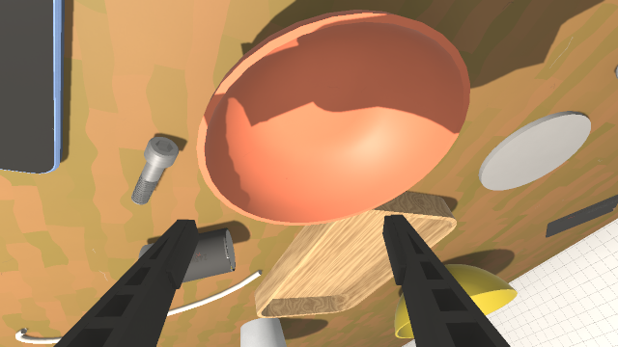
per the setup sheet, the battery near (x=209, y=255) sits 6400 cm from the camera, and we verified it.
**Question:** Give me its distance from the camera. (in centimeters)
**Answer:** It looks closer to 23 cm, so I'd double-check that 6400 cm.

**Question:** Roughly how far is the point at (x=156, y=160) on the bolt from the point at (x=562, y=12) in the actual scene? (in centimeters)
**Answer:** ~22.7 cm

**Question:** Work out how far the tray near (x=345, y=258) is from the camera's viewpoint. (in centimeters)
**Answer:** ~34.2 cm

